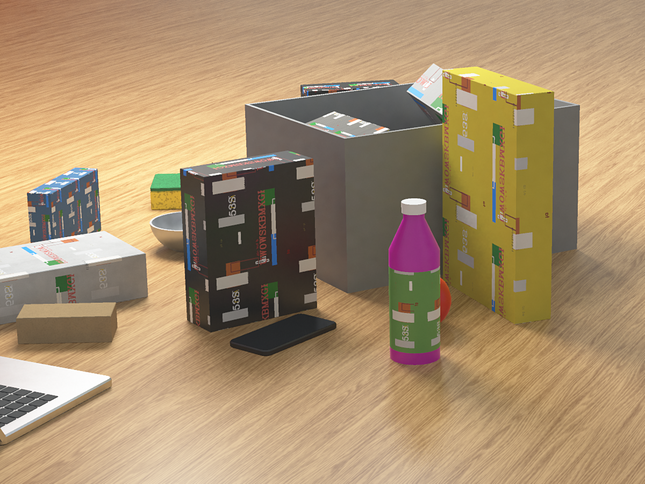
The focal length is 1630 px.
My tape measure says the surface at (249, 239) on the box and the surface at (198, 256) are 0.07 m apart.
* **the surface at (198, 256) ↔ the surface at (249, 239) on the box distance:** 0.07 m.
